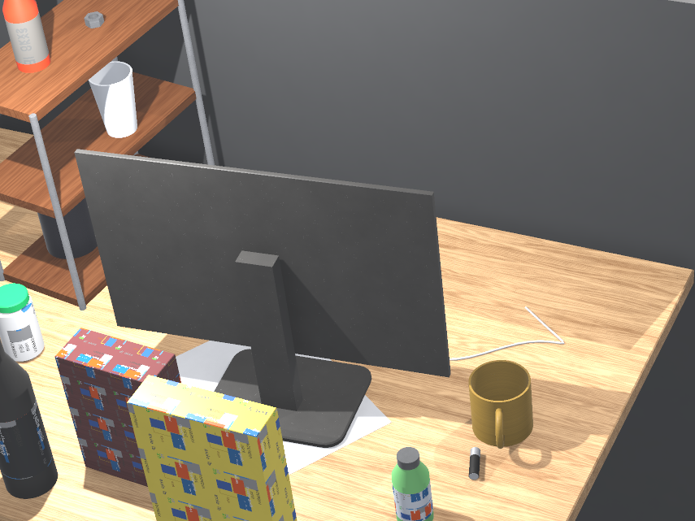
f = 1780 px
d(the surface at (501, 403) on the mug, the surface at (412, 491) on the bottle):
0.19 m
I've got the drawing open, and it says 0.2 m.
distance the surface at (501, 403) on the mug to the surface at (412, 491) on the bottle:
0.2 m
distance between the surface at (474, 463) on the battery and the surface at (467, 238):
0.54 m
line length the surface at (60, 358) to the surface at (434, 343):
0.53 m
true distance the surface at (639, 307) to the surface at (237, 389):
0.64 m
